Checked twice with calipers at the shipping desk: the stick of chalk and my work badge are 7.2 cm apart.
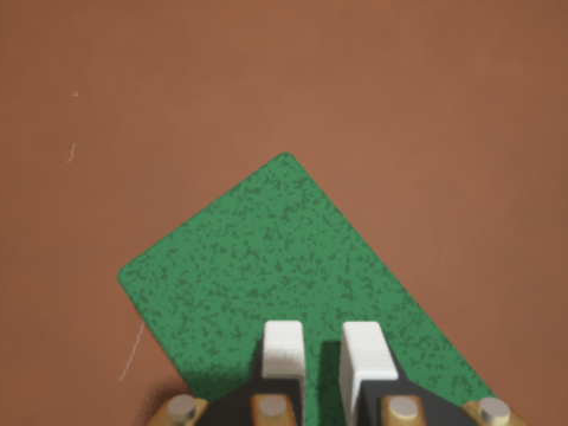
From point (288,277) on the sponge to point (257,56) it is 10.8 cm.
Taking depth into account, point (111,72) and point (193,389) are 13.8 cm apart.
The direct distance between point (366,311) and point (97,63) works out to 15.3 cm.
